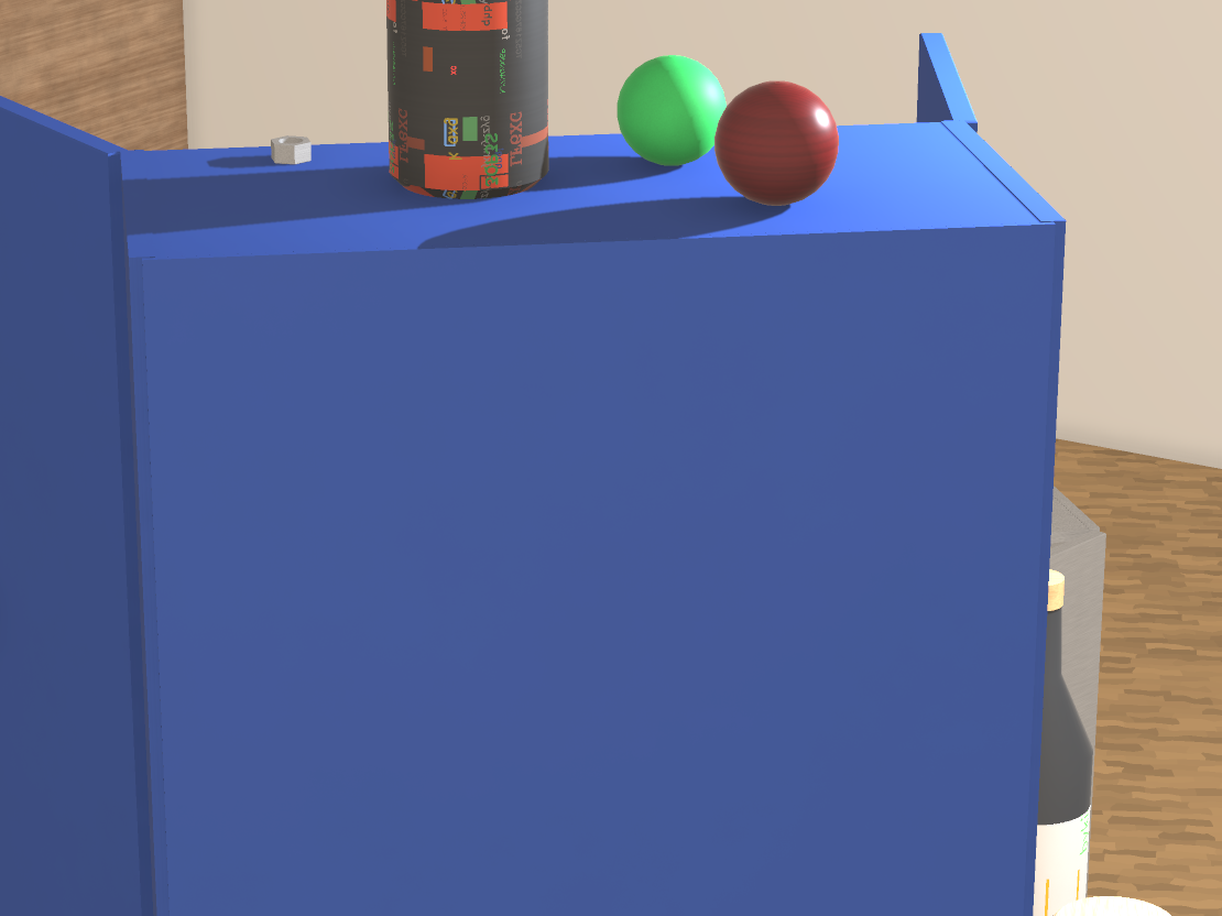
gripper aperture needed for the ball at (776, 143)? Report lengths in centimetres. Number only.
6
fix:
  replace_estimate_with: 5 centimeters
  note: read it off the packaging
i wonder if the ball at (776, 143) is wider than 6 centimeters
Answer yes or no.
no
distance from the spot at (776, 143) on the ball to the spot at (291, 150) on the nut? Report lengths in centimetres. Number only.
22
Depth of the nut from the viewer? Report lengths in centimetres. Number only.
152
